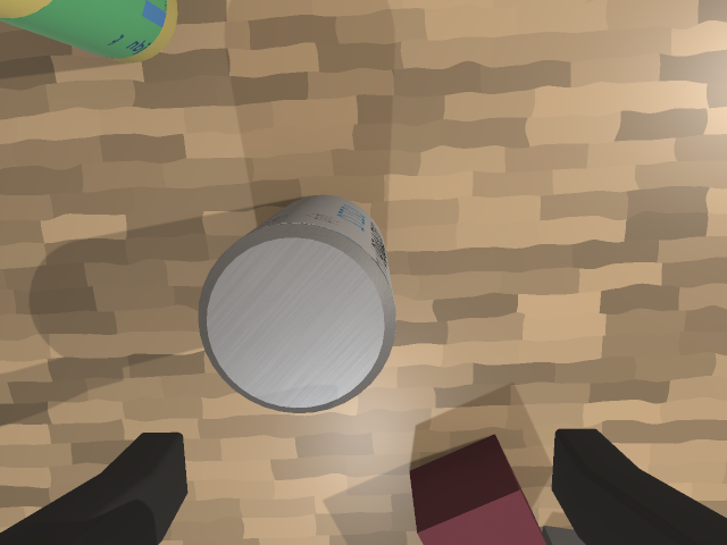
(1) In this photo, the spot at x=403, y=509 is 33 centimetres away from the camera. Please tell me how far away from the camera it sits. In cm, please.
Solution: 33
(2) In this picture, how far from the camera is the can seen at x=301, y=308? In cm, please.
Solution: 17.9
